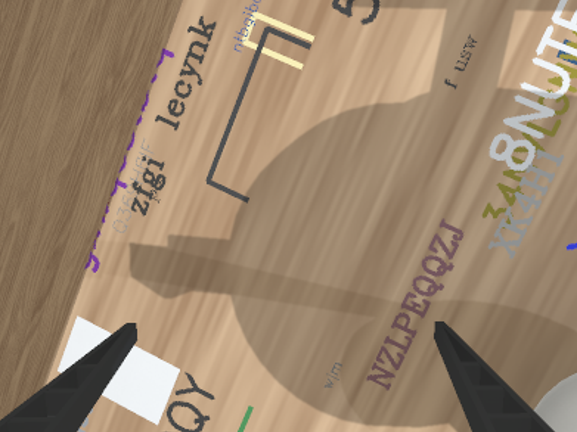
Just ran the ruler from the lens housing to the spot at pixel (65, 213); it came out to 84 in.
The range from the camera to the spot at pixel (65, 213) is 84 in.
